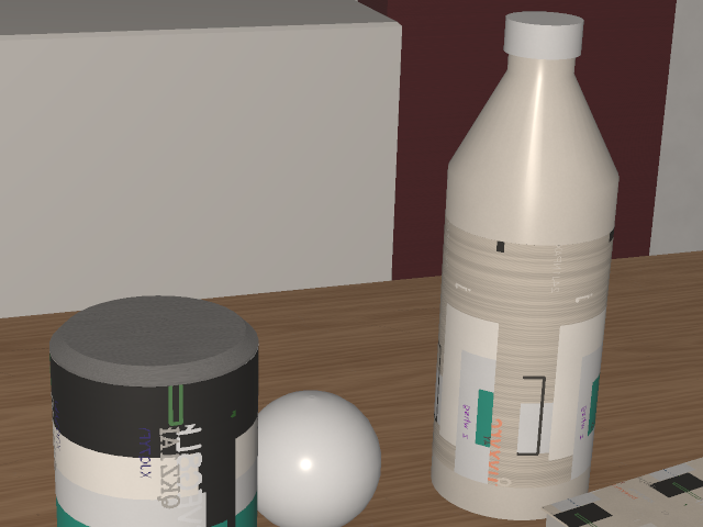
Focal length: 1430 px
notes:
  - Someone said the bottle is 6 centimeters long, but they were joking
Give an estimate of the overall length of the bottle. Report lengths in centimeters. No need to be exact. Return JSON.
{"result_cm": 21}
